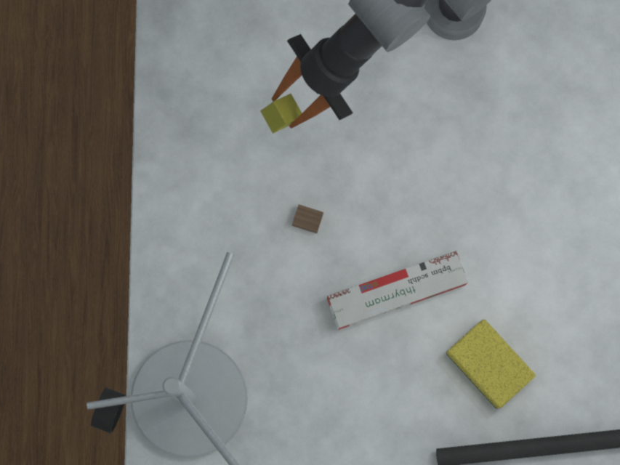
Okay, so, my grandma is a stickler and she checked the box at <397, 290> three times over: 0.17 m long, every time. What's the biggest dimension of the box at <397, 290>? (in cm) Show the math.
True span ≈ 17.0 cm (as stated)
No estimate is needed, so the answer is 17.0 cm.
